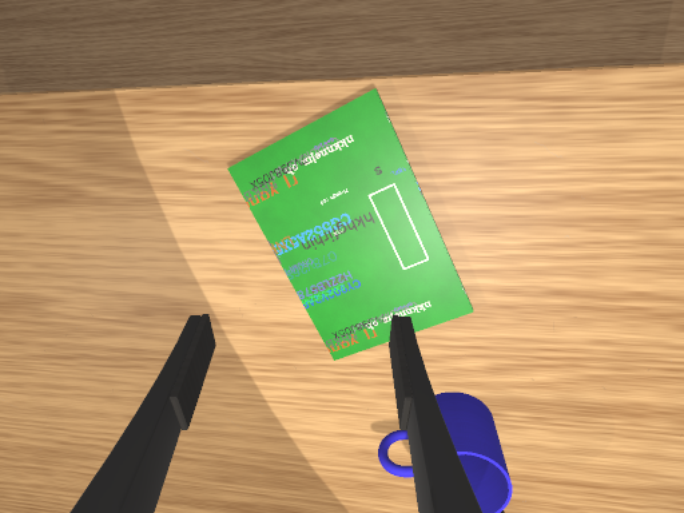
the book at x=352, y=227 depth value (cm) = 37
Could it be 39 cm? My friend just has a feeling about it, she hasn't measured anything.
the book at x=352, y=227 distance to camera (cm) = 37
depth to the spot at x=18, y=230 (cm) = 44.1
